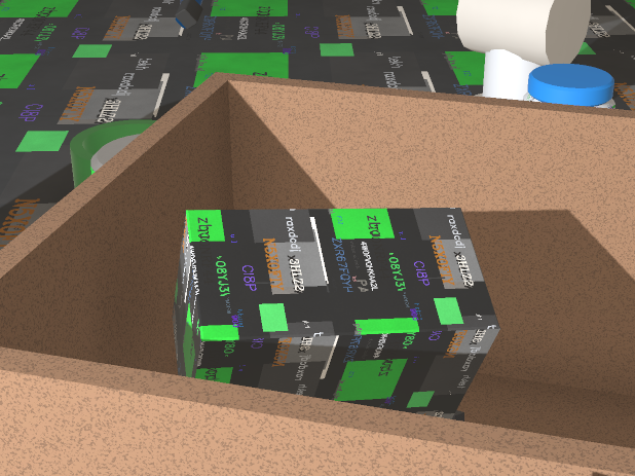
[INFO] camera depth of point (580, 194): 56 cm
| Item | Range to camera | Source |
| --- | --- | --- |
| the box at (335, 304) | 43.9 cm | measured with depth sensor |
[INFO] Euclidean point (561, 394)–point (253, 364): 25.3 cm
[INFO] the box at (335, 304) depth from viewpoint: 43.9 cm
